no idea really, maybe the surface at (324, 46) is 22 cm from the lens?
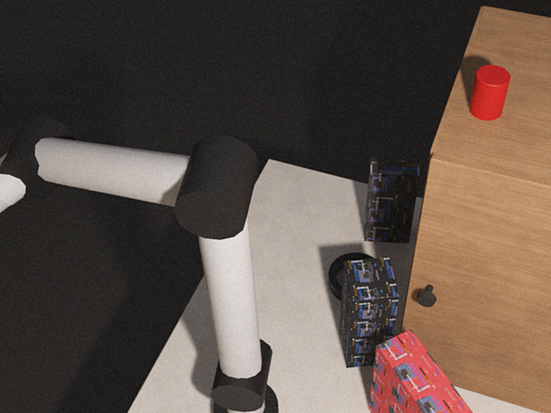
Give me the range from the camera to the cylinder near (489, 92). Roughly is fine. Somewhere near 93 cm.
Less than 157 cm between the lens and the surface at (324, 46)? no
